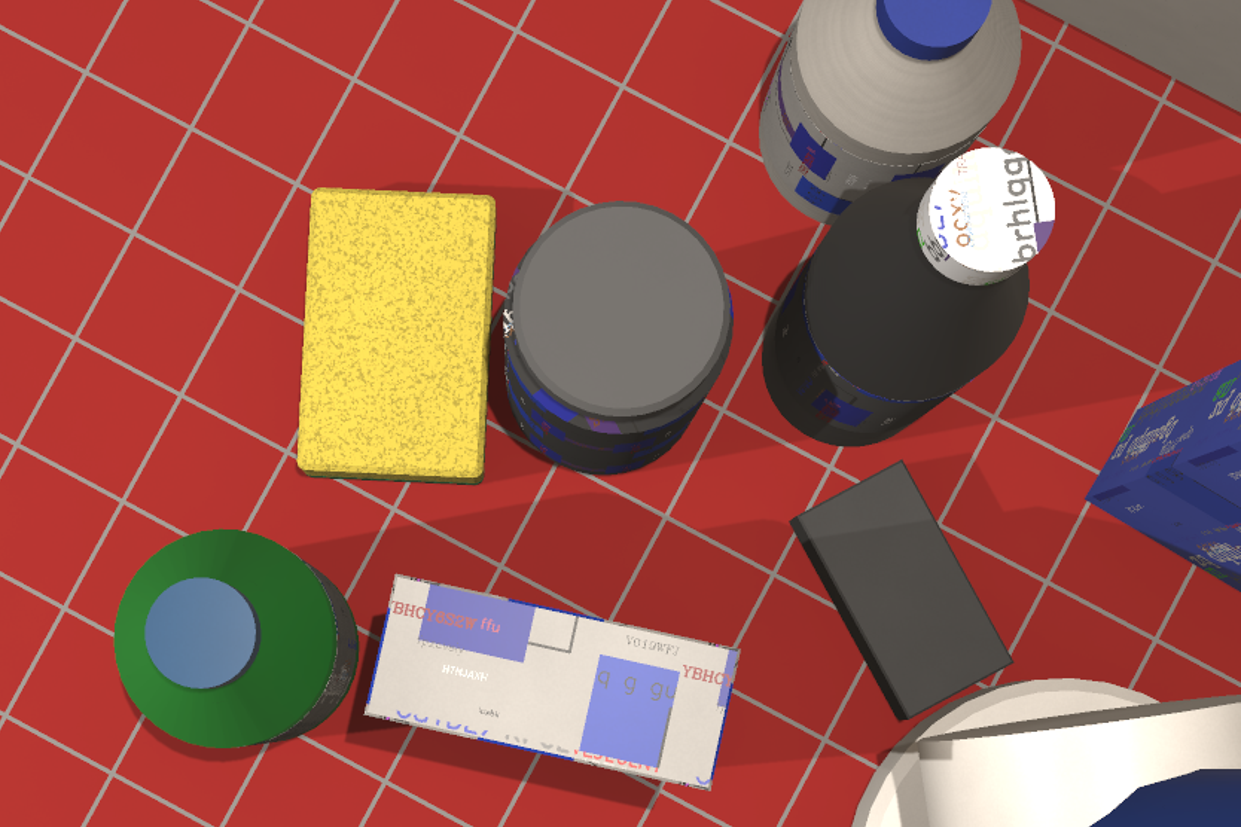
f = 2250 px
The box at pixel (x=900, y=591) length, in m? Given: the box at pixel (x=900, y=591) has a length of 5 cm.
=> 0.05 m
